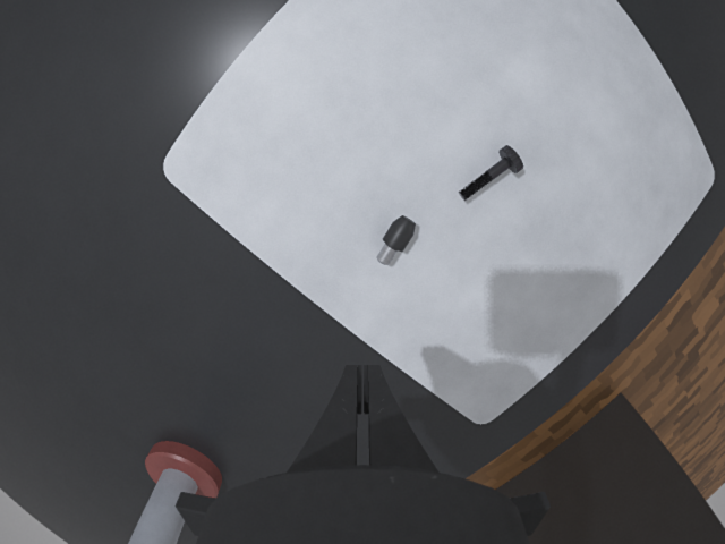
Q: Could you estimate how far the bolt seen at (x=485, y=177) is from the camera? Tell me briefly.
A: 0.22 m.
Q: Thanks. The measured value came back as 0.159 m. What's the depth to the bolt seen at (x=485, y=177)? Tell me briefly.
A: Depth: 0.159 m.
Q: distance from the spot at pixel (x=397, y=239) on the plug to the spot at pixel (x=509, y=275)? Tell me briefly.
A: Straight line: 0.068 m.
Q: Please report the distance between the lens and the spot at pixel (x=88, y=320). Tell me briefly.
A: The depth is 0.197 m.
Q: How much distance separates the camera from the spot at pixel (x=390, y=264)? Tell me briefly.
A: 0.183 m from the camera.
